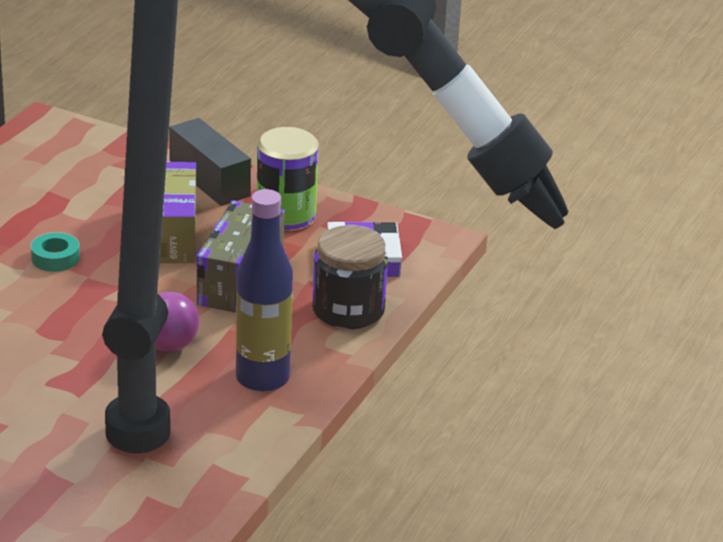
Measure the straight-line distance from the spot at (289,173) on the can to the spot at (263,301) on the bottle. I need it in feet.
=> 1.1ft.
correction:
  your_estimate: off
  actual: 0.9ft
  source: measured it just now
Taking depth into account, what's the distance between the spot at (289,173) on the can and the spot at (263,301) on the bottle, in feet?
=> 0.9ft.
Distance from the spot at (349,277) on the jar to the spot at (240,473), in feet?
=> 0.8ft.
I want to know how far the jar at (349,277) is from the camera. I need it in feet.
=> 6.3ft.
